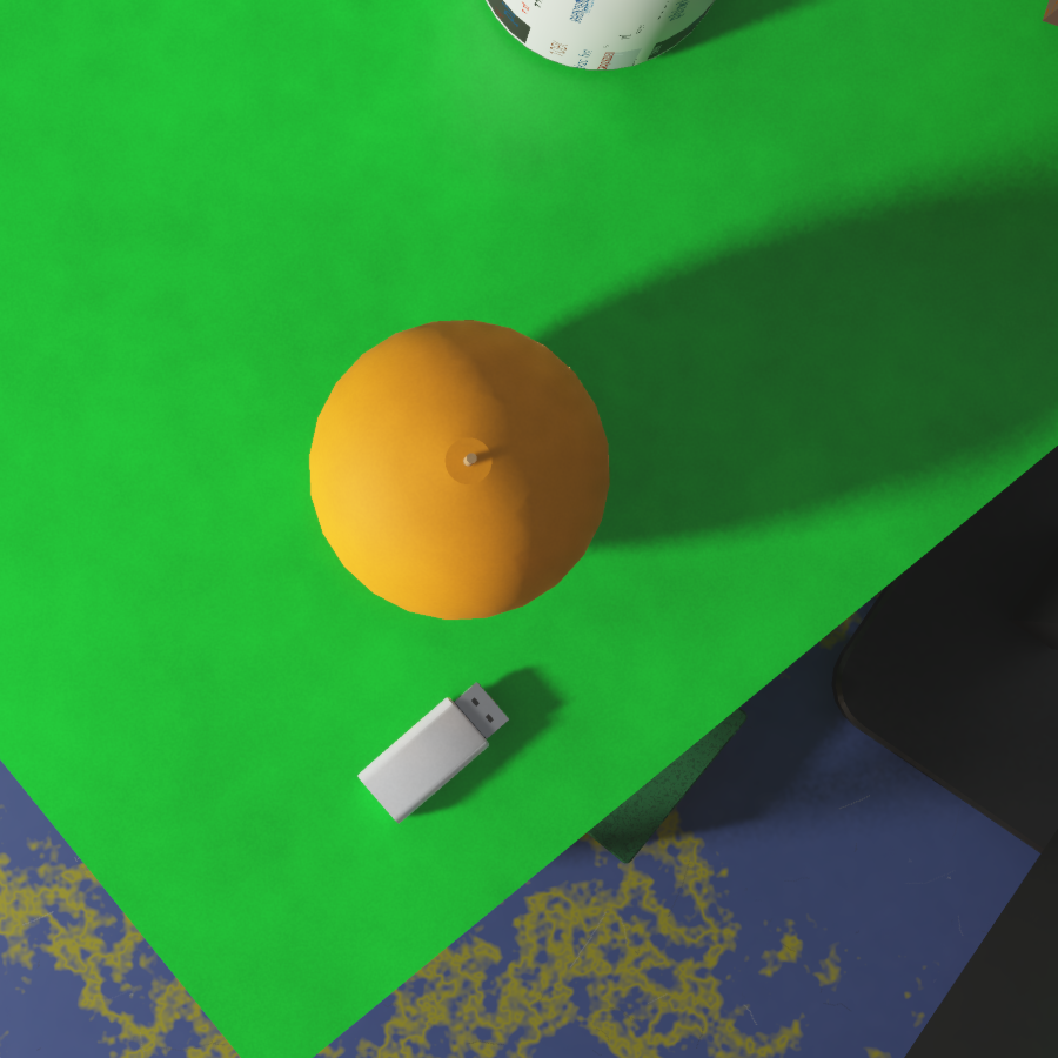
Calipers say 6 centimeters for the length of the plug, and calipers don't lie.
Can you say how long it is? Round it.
Based on your figure, 6 centimeters.
